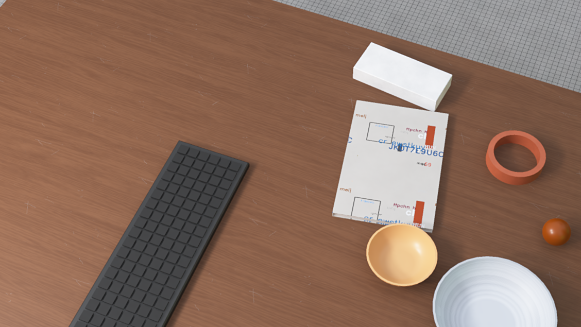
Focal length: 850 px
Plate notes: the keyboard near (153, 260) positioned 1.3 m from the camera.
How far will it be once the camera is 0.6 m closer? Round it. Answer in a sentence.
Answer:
That would be 0.7 m.
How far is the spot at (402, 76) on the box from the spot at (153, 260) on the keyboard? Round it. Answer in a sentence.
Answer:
I get 0.5 m.
